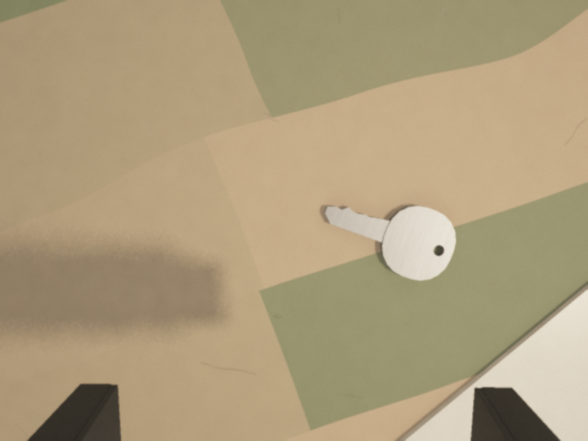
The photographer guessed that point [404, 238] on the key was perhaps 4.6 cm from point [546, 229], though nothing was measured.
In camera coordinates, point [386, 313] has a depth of 20.5 cm.
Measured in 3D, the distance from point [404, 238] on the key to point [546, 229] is 5.3 cm.
